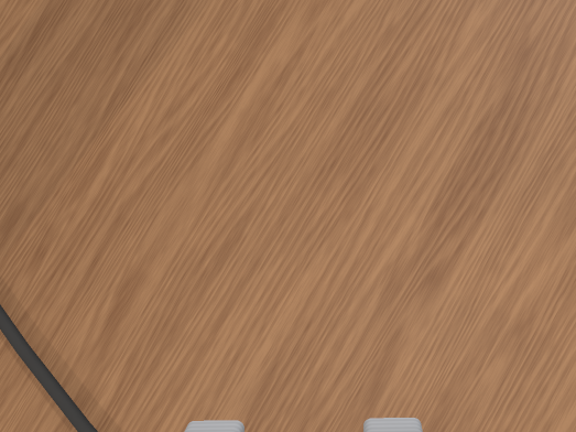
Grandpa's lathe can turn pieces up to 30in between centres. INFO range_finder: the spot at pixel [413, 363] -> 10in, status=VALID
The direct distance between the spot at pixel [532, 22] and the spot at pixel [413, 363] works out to 7in.
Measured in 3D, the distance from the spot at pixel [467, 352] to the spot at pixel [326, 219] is 3in.
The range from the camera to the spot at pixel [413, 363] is 10in.
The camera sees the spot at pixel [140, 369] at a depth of 11in.
